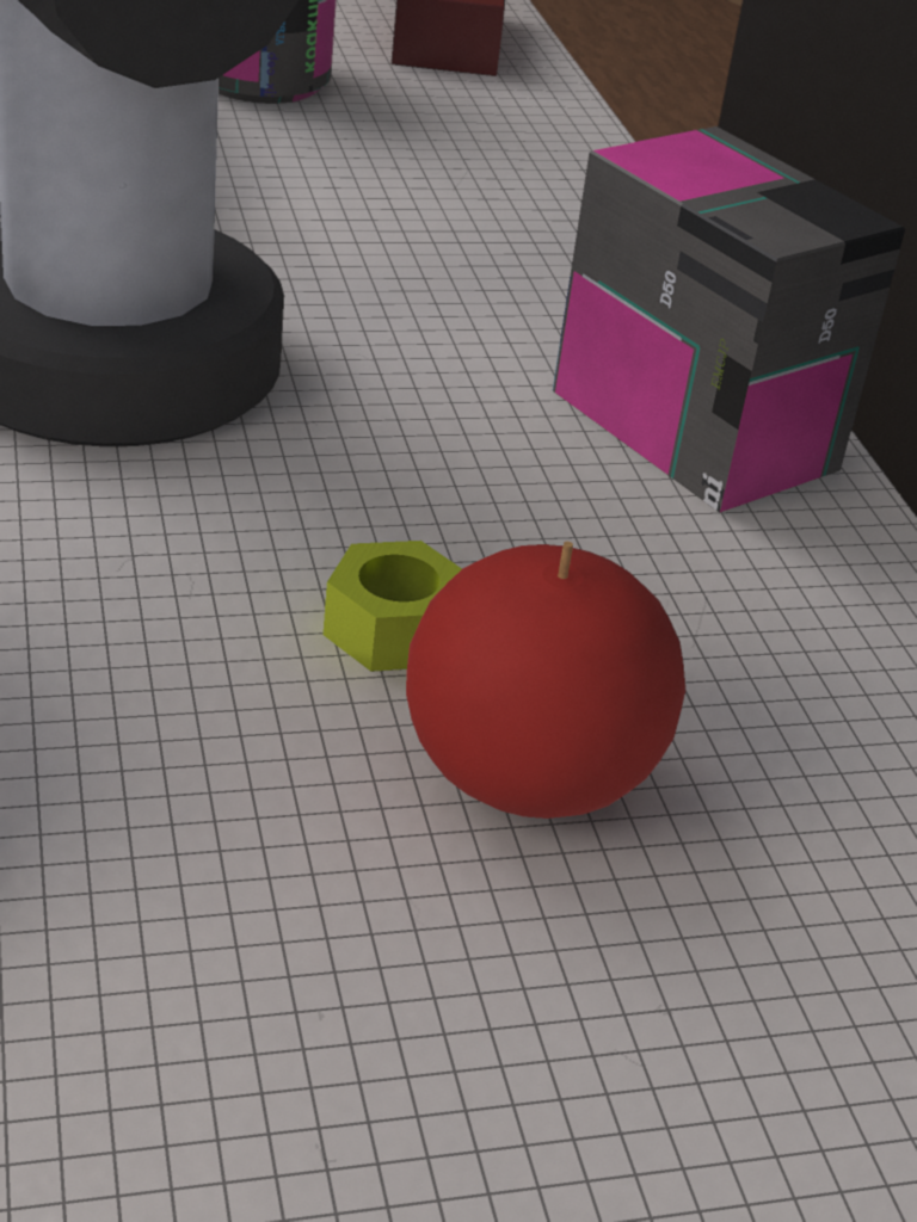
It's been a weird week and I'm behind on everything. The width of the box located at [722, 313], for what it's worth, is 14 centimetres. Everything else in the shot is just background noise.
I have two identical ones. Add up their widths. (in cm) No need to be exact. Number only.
28

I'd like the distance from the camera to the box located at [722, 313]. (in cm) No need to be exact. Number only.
76

